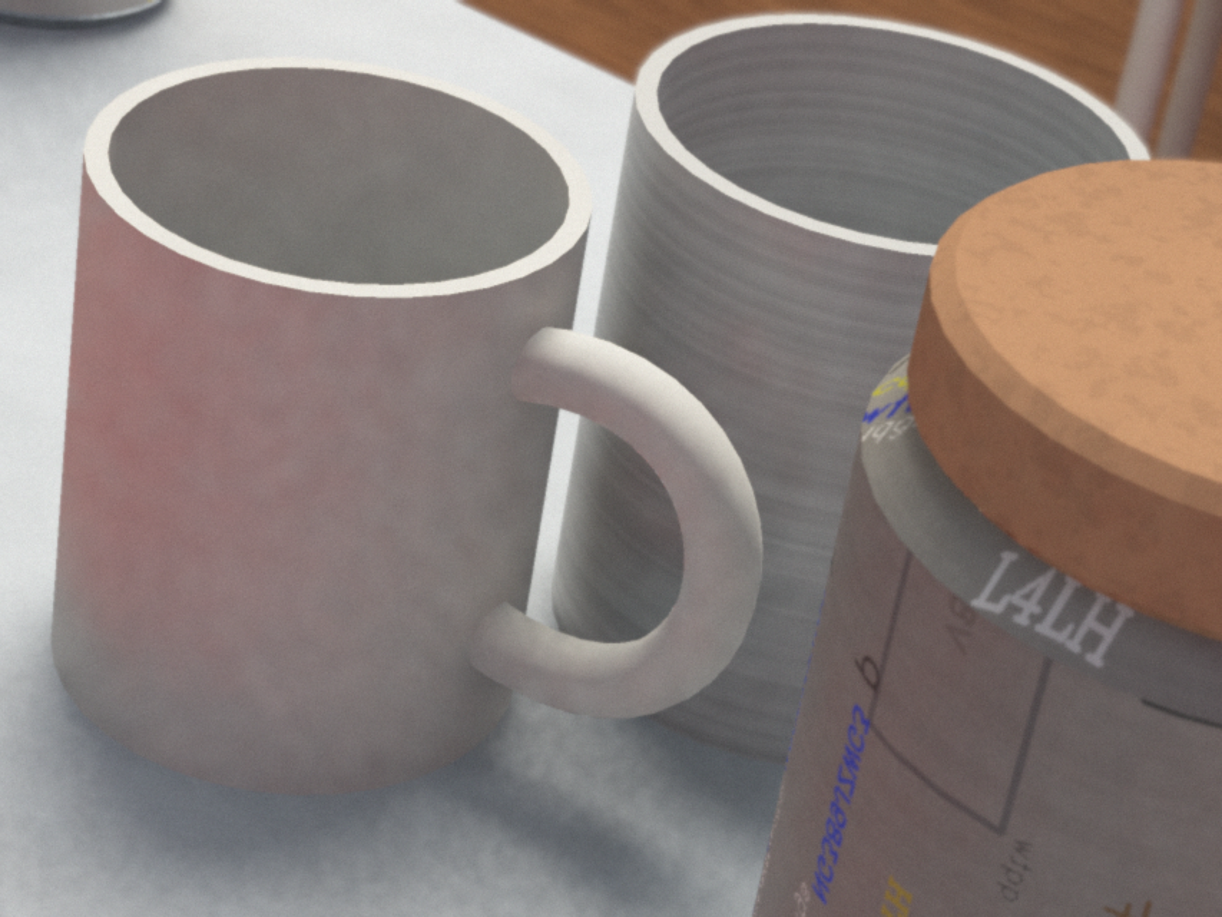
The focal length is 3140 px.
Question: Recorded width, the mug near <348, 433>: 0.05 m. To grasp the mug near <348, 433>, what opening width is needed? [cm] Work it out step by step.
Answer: True span ≈ 5.0 cm (as stated)
Answer: 5.0 cm
